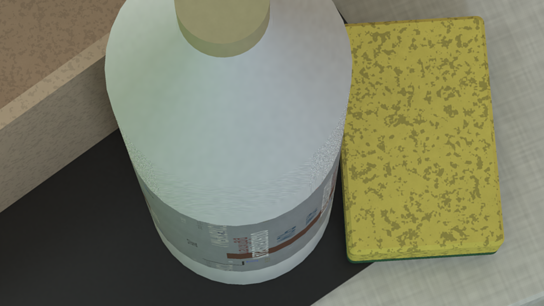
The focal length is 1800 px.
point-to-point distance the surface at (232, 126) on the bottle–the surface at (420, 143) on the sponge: 25 cm
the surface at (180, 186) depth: 65 cm
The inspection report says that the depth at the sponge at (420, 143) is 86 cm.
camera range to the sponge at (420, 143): 86 cm
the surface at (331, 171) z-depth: 73 cm
